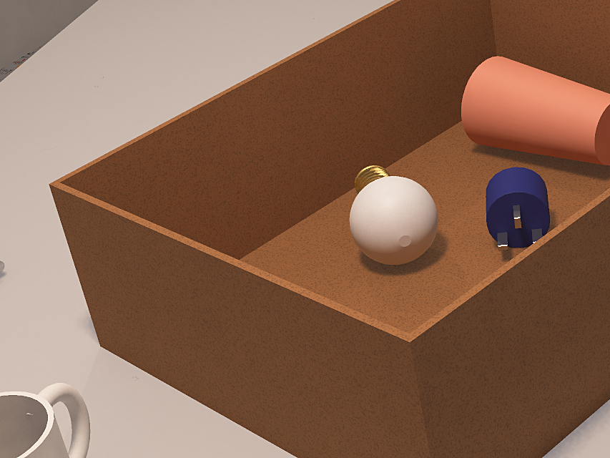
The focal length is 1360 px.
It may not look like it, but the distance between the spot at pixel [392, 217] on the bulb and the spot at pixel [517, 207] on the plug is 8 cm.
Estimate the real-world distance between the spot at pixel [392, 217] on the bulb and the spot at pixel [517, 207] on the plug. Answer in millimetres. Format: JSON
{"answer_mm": 80}
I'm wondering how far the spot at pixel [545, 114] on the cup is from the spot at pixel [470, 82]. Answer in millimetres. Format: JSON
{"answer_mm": 68}
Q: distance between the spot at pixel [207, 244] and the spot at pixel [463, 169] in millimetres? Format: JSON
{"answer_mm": 202}
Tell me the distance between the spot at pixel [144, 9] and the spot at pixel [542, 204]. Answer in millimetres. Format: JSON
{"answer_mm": 679}
